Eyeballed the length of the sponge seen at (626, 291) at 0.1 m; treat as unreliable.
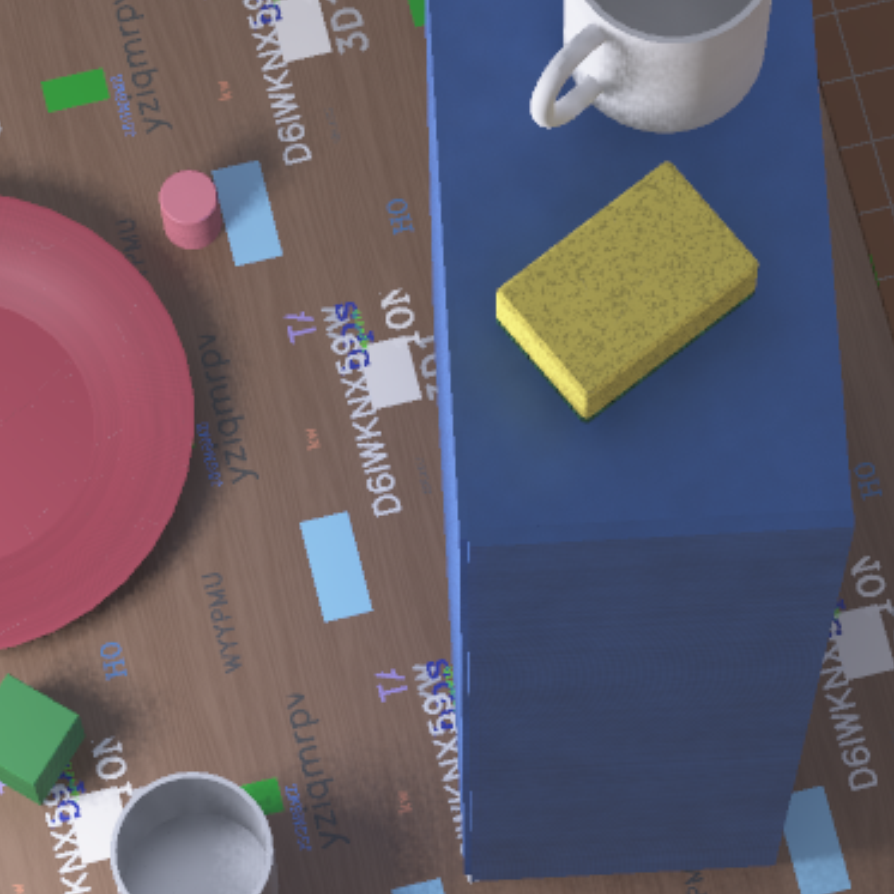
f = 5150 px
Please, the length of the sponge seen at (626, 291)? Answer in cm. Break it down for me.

Distance from the camera: about 216.0 cm
Endpoints: (532, 364), (720, 219)
Apparent size = sqrt((720 - 532)^2 + (364 - 219)^2) = 237 px
Real size = distance from the camera * apparent size / focal length = 216.0 * 237 / 5150 = 9.9 cm
